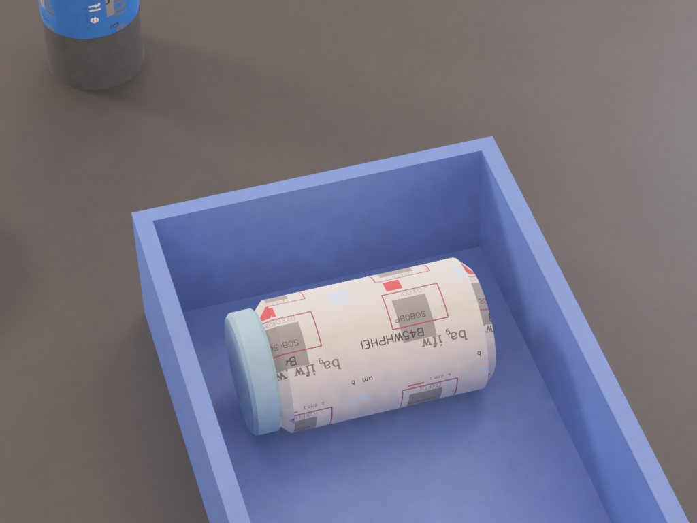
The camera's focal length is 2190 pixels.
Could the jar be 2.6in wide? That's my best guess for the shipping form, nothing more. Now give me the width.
2.7in

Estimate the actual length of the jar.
5.4in

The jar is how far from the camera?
43in

